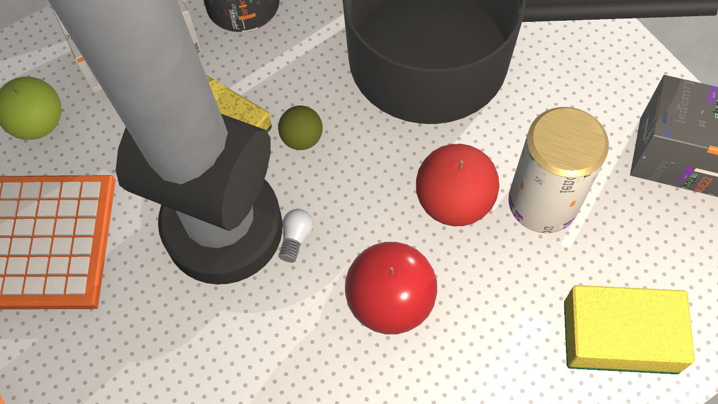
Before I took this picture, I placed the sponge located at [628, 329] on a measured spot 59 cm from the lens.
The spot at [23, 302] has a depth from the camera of 63 cm.
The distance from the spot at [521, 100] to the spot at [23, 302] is 42 cm.
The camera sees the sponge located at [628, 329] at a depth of 59 cm.
